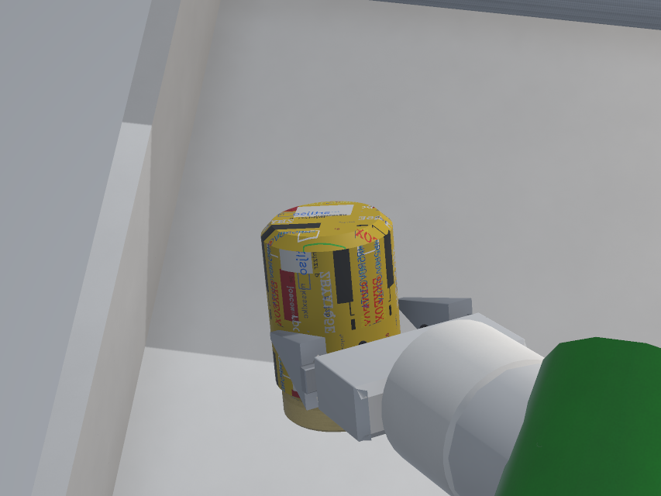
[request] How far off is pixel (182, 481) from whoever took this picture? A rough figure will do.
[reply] Approximately 105 centimeters.
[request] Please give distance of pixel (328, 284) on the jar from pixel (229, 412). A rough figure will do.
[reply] Approximately 30 centimeters.
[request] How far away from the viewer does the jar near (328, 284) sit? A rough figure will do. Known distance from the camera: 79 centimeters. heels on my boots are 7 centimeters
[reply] 79 centimeters.
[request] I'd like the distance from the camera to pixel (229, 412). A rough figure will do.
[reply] Approximately 107 centimeters.
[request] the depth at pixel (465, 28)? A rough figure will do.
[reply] Approximately 122 centimeters.
